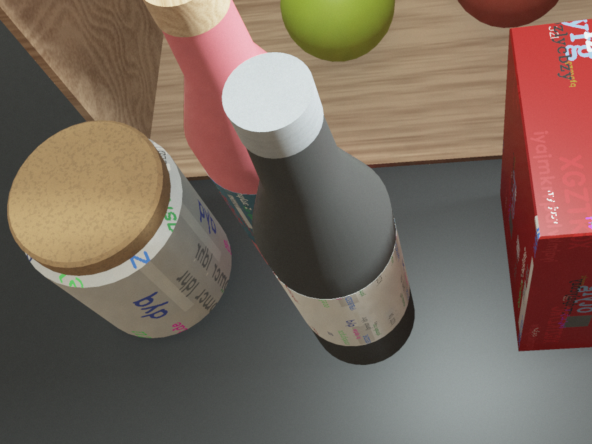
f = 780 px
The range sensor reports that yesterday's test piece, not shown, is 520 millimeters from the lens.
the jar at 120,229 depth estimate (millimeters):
376
